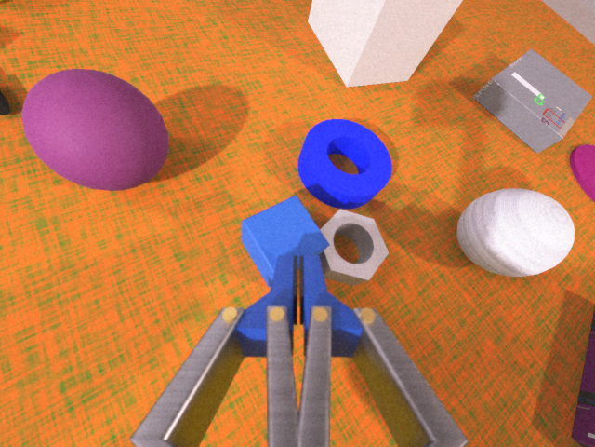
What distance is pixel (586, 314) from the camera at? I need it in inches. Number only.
7.2
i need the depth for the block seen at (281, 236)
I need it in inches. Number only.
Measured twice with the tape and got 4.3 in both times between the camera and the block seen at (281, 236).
4.3
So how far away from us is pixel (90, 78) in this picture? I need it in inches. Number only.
3.7
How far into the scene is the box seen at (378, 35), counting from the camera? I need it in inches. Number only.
6.8
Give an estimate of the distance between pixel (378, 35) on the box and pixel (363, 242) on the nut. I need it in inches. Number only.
5.8
